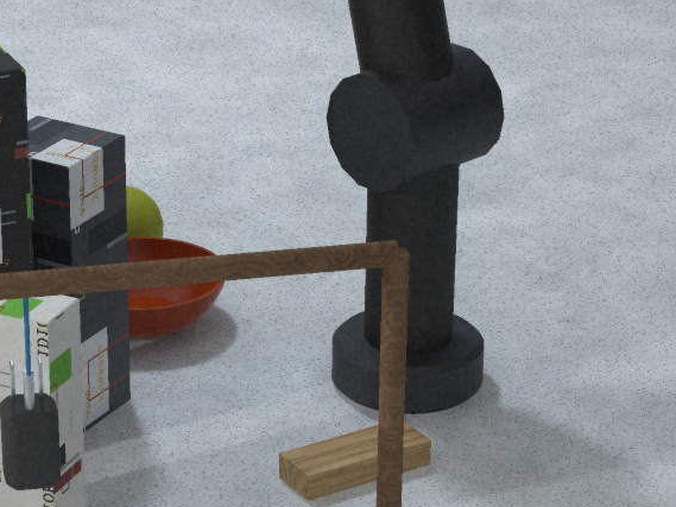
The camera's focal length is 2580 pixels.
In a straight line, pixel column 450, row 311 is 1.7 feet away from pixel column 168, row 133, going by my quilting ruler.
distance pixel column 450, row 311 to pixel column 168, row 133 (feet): 1.7
